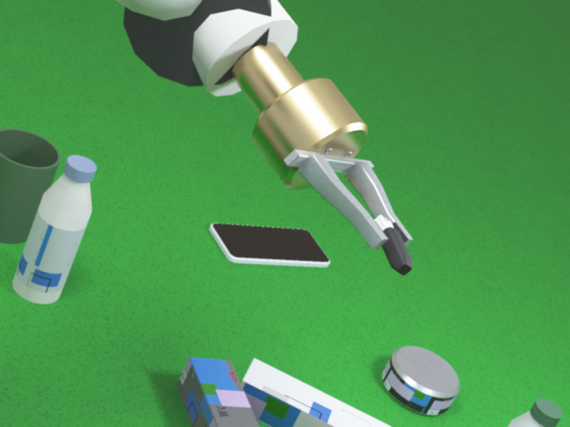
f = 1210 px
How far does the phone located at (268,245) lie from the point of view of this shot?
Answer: 150.9 centimetres
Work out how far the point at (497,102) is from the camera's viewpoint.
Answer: 231.5 centimetres
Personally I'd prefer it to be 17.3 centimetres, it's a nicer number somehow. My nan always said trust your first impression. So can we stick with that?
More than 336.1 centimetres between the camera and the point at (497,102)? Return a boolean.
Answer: false
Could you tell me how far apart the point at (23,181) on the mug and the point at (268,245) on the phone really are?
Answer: 35.7 centimetres
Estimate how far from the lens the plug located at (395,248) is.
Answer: 82.9 centimetres
